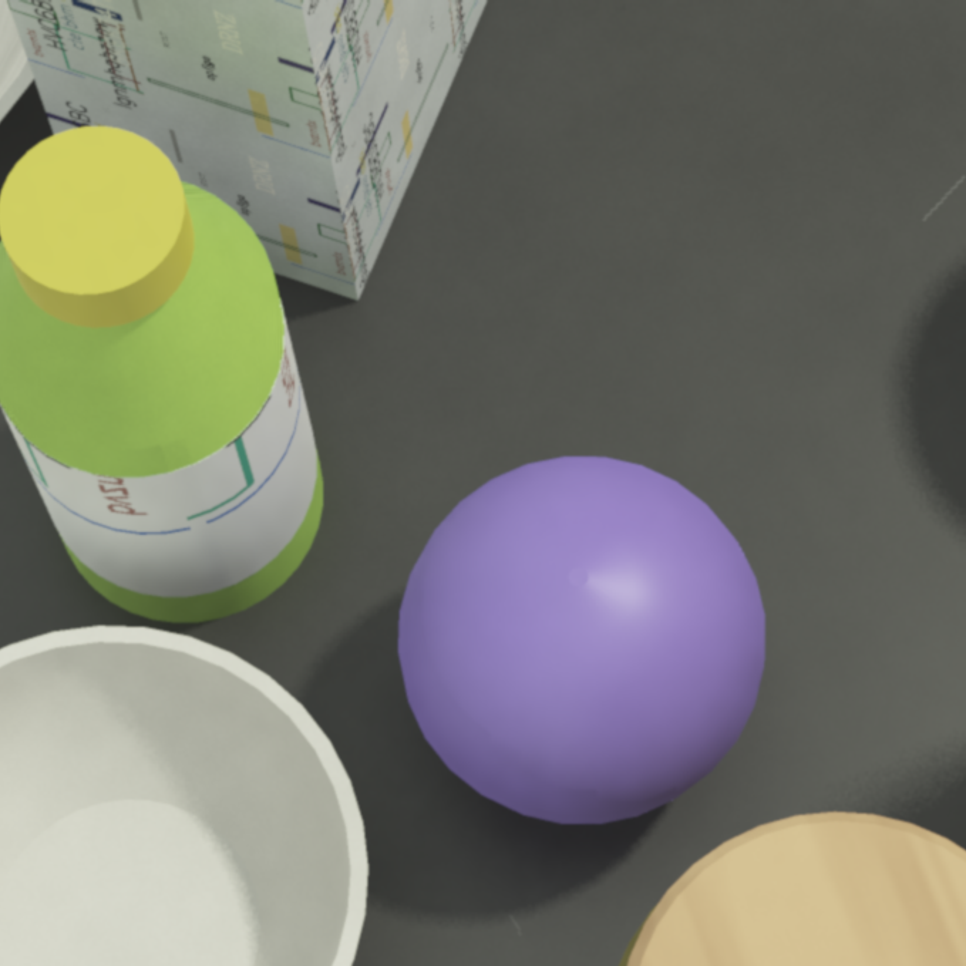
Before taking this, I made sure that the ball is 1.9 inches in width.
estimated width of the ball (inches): 1.9
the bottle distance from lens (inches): 16.6
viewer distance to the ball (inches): 17.2
